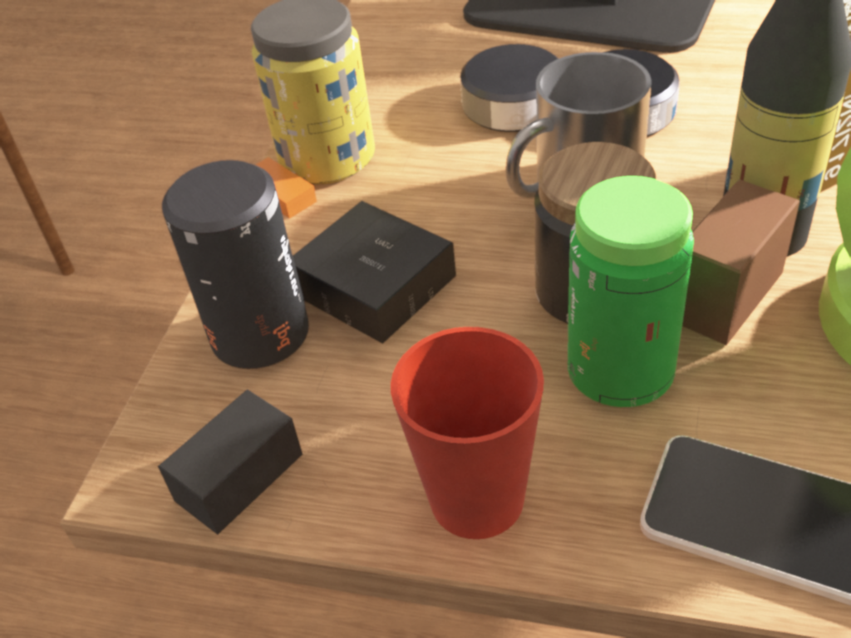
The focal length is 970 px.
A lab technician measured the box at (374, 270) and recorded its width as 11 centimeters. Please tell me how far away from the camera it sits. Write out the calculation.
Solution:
Physical size = 11.0 cm, as given
Edge pixels: (324, 311), (417, 226)
Apparent size = sqrt((417 - 324)^2 + (311 - 226)^2) = 126 px
Distance = focal length * physical size / apparent size = 970 * 11.0 / 126 = 84.7 cm
